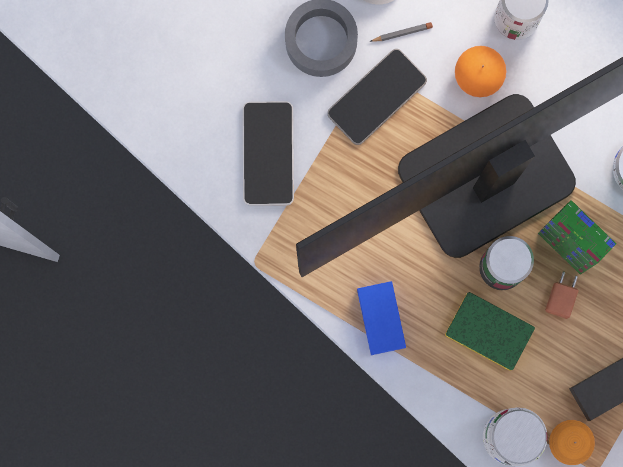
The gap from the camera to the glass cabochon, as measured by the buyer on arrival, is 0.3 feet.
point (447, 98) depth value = 9.2 feet.
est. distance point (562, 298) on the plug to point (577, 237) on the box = 0.5 feet.
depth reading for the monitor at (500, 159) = 8.2 feet.
